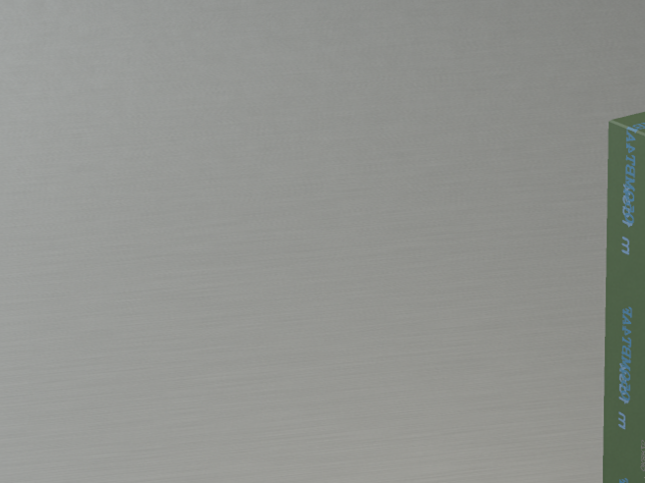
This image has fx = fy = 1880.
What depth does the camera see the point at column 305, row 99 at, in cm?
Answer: 142.2
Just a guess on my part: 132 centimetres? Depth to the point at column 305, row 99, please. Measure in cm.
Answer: 142.2
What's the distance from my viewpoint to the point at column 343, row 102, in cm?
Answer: 141.2
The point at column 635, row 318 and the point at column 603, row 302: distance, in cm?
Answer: 31
